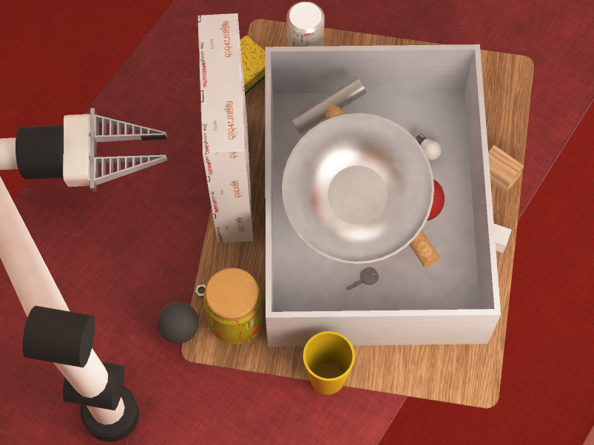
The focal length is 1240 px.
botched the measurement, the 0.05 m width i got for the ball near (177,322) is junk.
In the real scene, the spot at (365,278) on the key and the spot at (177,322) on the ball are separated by 0.27 m, point to point.
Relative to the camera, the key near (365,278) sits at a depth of 1.72 m.
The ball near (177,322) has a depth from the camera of 1.64 m.
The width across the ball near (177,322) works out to 0.06 m.
